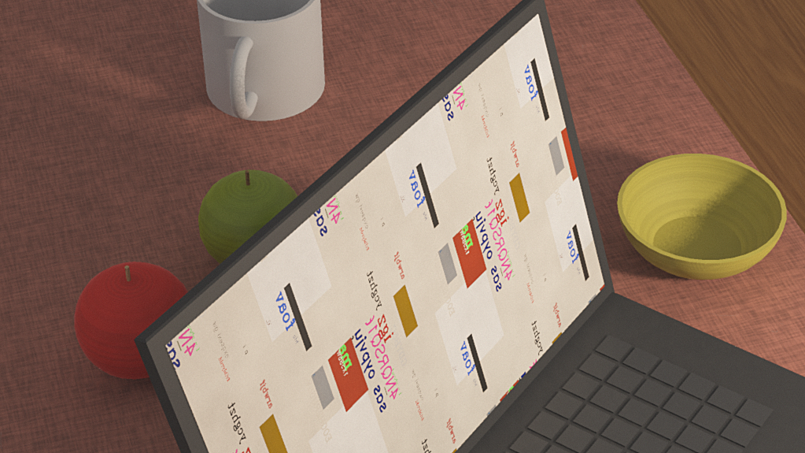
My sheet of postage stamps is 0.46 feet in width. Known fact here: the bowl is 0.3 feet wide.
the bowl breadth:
0.3 feet
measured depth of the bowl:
3.5 feet
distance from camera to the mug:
3.6 feet
